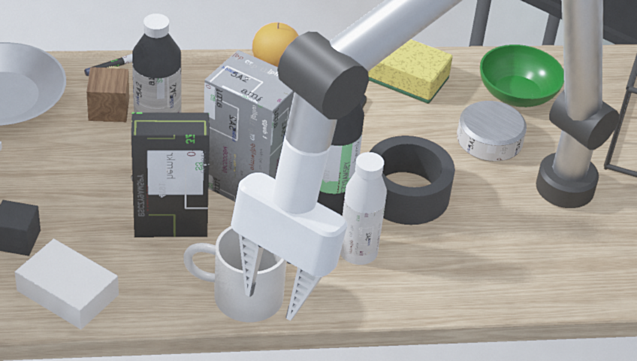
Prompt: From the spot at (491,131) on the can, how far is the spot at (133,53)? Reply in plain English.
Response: Somewhere around 0.45 metres.

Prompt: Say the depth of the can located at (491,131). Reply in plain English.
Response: About 1.73 metres from the camera.

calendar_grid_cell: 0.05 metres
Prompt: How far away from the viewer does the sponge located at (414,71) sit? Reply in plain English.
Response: That's 1.8 metres.

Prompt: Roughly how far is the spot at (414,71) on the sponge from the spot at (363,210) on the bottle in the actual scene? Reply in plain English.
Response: About 0.32 metres apart.

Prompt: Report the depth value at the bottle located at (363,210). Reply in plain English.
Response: Somewhere near 1.54 metres.

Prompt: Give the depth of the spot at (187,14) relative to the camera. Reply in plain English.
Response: I'd estimate 3.25 metres.

